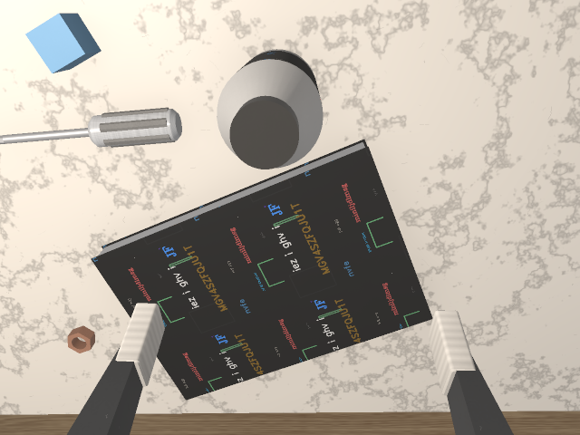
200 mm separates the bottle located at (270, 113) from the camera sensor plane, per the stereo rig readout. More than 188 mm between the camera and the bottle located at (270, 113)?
yes
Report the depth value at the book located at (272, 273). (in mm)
359 mm
